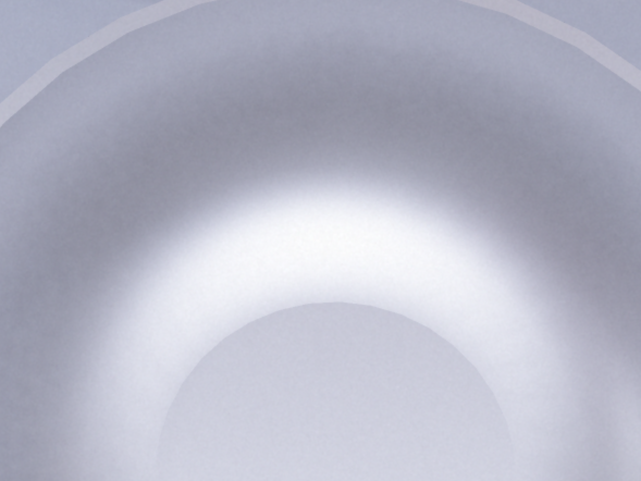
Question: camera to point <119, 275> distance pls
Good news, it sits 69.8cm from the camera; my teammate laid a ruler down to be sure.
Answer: That's 69.8cm.

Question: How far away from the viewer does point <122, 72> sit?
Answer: Depth: 68.4cm.

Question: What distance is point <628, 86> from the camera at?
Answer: The depth is 67.6cm.

